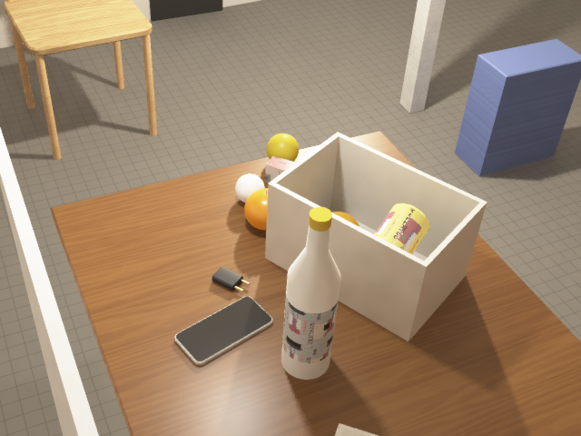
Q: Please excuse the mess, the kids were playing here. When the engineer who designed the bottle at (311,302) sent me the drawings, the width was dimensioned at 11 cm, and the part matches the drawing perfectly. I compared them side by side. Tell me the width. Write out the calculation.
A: True size ≈ 11.0 cm (given)
There's nothing to calculate: the width is 11.0 cm.
